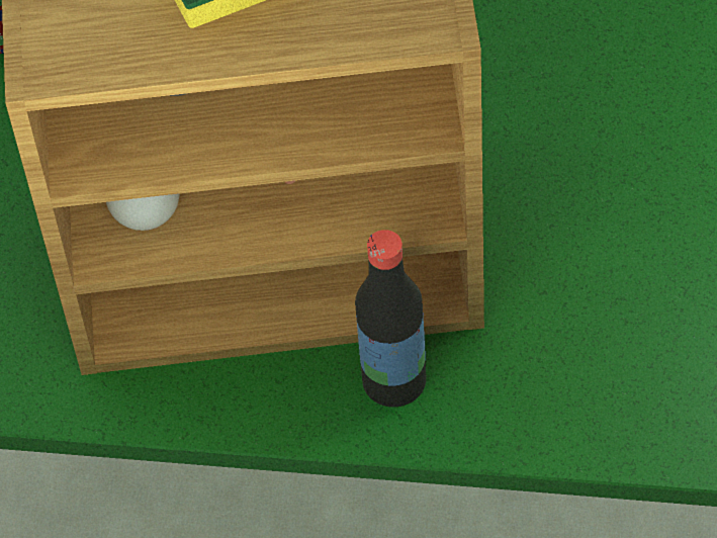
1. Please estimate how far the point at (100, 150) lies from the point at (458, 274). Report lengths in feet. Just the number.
1.4
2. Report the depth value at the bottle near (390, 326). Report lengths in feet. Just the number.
7.2
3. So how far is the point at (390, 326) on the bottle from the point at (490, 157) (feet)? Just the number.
1.1
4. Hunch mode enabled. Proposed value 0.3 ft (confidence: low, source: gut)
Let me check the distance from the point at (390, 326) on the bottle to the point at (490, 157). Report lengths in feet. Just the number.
1.1
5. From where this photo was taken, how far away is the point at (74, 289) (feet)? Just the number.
7.3
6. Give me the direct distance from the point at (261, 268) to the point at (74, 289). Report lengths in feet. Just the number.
0.6
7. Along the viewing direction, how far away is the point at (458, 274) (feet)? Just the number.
7.8
